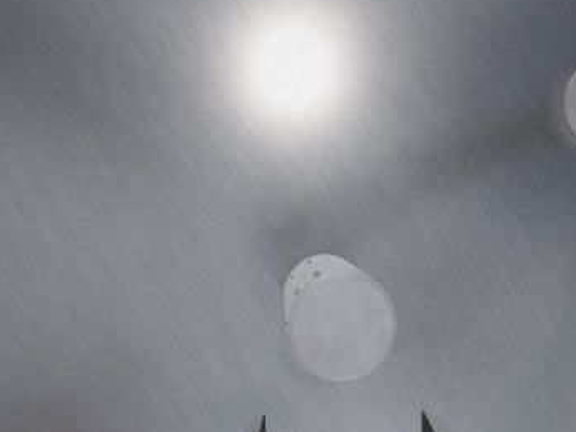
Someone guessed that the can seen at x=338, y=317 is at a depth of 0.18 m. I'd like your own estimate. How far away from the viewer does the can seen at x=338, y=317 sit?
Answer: 0.264 m
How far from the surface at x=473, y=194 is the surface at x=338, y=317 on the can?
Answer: 0.204 m
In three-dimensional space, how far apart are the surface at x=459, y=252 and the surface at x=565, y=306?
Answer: 0.121 m
